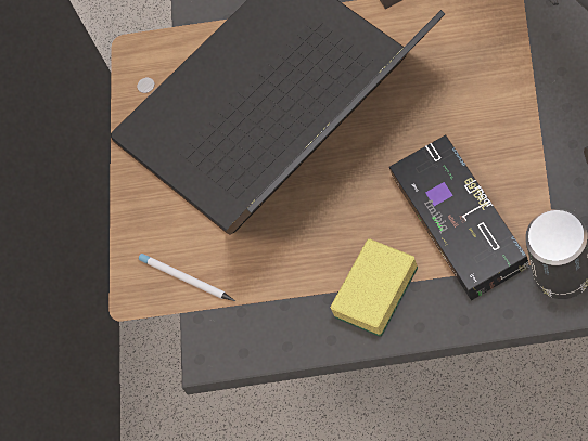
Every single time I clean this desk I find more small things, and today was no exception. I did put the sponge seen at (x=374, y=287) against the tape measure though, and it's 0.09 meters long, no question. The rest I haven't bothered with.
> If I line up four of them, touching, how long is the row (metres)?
0.36 m
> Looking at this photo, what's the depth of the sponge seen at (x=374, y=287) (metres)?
1.85 m
